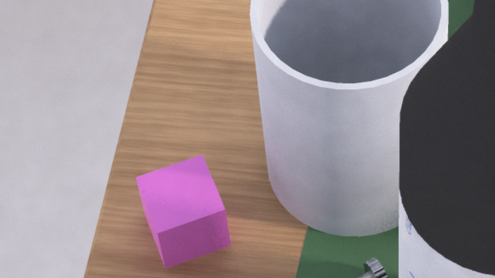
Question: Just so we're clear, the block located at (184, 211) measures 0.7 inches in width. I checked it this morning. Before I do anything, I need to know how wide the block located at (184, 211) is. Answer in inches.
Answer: 0.7 inches

